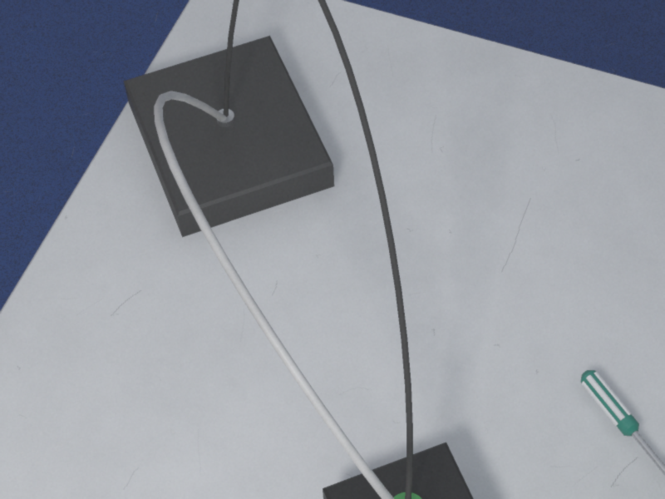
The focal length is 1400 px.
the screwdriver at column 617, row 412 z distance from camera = 0.877 m.
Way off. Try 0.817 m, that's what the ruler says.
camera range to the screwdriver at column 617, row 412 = 0.817 m.
